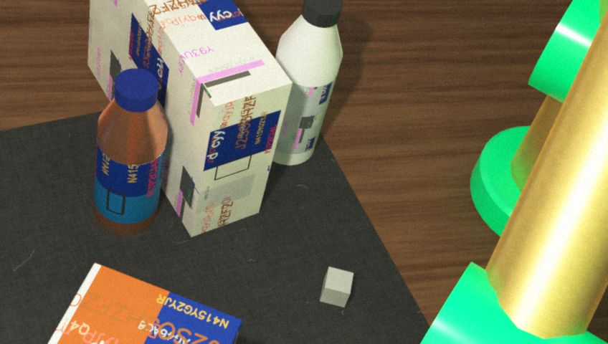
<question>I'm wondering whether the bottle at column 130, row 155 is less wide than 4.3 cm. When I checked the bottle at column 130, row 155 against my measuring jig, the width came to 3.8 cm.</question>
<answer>yes</answer>
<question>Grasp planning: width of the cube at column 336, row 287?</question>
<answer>1.6 cm</answer>
